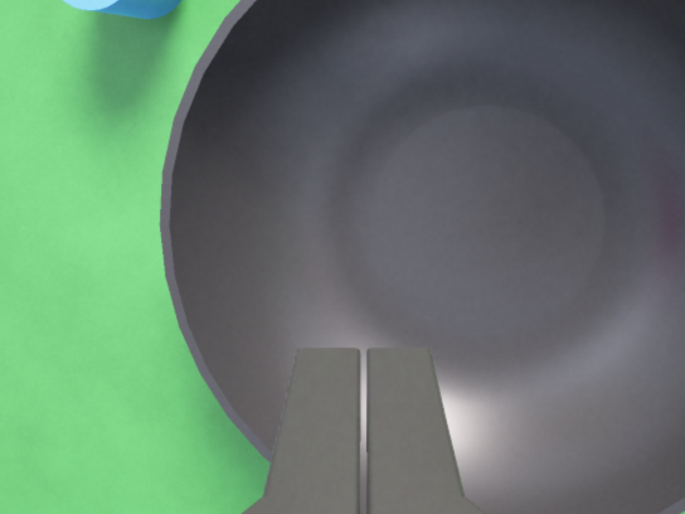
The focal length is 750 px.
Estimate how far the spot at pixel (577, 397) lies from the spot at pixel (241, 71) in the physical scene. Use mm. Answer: I get 134 millimetres.
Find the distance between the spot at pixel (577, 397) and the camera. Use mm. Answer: The depth is 218 millimetres.
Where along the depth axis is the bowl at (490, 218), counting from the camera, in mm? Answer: Depth: 222 millimetres.
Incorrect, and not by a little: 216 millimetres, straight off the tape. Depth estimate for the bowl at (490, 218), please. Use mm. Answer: Based on your figure, 216 millimetres.
